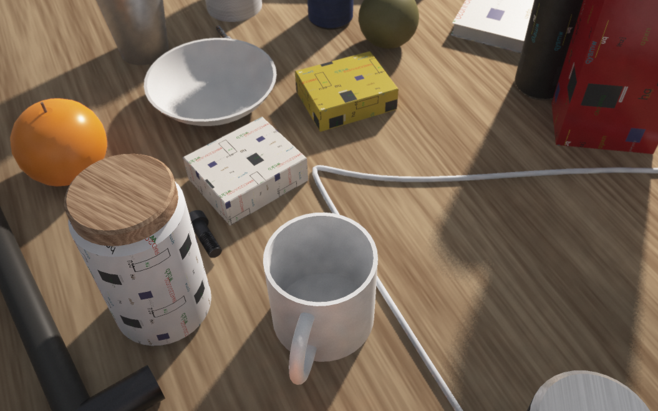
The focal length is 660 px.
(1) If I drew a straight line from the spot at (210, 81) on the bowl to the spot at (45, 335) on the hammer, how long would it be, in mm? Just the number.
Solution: 322
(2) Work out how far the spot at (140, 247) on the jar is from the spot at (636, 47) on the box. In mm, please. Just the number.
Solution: 423
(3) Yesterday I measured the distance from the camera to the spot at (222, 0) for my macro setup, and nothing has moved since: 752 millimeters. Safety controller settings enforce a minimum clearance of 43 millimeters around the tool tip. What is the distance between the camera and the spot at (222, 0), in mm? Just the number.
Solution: 752
